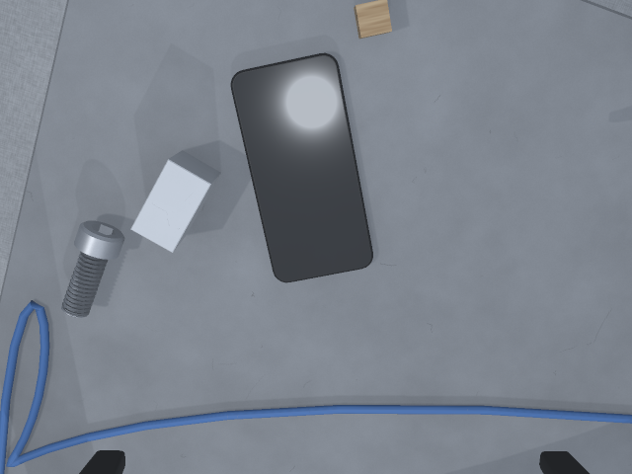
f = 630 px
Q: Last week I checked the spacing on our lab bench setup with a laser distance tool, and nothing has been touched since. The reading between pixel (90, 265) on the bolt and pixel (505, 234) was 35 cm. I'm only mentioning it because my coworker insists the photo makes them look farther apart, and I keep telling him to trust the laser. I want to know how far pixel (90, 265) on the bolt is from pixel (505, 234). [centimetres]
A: 35
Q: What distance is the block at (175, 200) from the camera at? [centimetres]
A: 47.6
